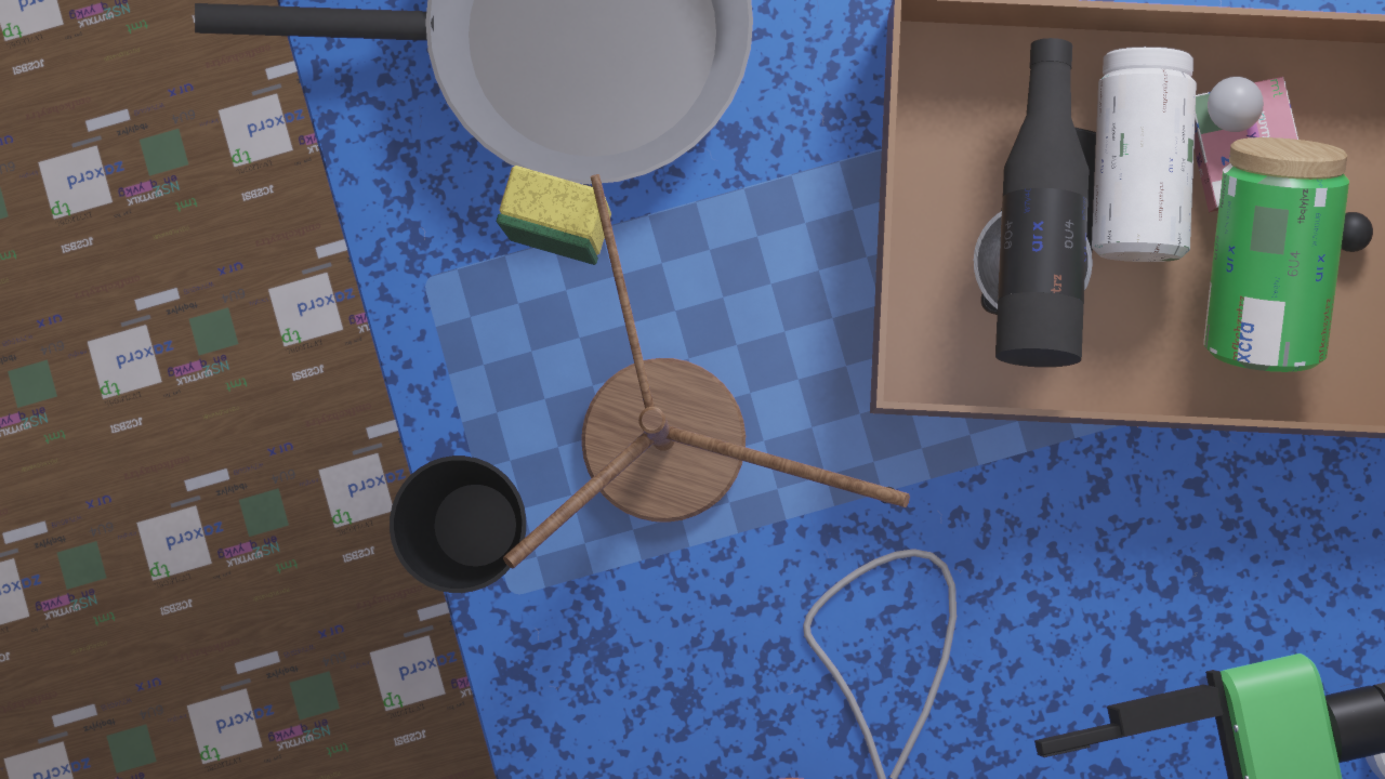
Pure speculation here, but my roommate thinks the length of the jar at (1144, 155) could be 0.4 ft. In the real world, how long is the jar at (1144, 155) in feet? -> 0.5 ft.
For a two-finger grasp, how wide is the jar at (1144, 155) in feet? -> roughly 0.2 ft
